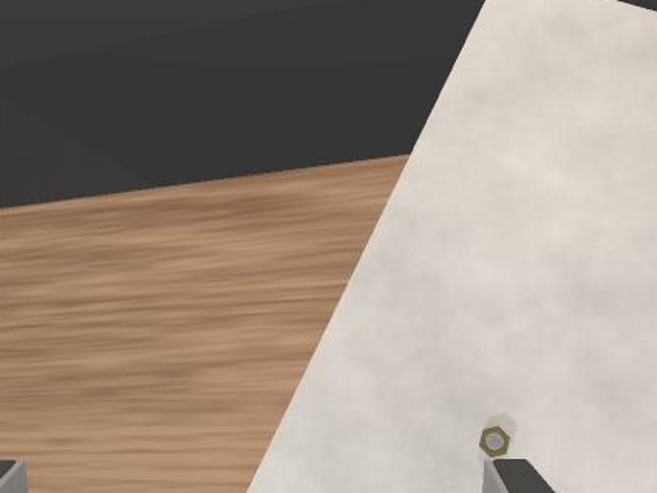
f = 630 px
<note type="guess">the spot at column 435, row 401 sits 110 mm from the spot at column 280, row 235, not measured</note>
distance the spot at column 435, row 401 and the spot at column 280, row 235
Close to 152 mm.

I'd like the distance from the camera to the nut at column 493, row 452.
361 mm, roughly.

